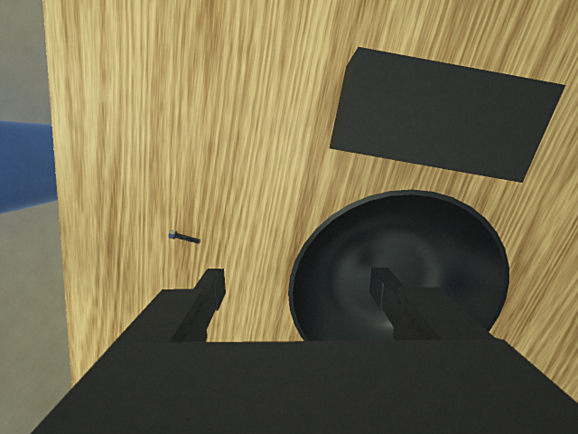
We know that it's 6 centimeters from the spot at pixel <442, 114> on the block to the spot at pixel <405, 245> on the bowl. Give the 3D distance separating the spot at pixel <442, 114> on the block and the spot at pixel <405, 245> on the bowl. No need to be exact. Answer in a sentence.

It comes to 6 centimeters.

